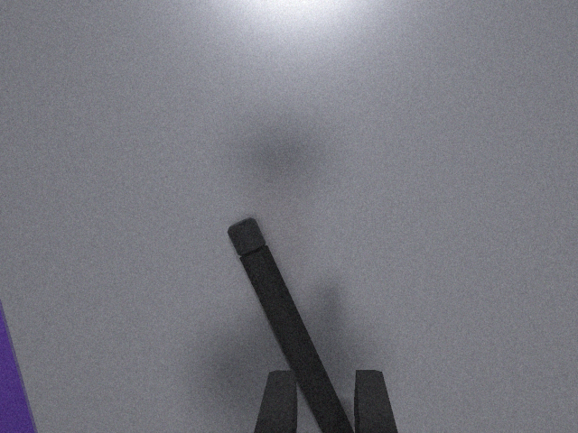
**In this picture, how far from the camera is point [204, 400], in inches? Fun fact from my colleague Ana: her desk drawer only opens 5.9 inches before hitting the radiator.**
I'd say 6.1 inches.

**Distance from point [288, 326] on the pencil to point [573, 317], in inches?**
Estimated: 3.4 inches.

